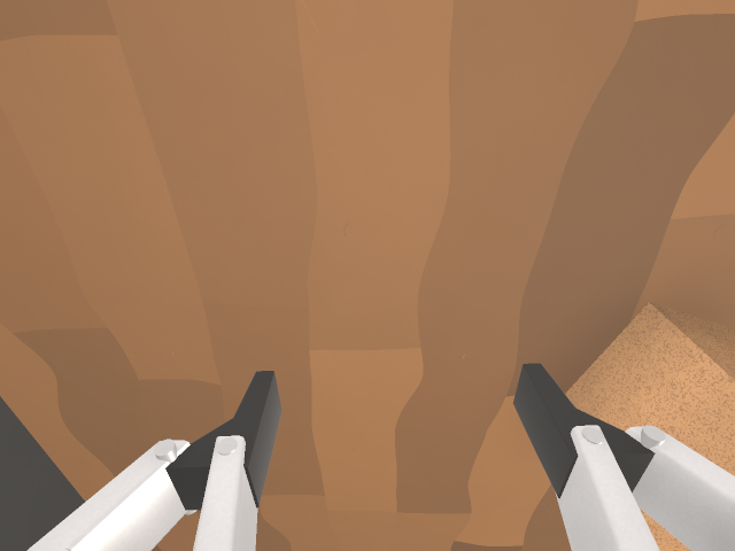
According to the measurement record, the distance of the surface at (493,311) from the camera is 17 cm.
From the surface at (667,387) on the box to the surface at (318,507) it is 23.7 cm.
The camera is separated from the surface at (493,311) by 17 cm.
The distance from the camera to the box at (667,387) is 14.6 cm.
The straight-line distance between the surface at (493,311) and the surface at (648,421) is 7.5 cm.
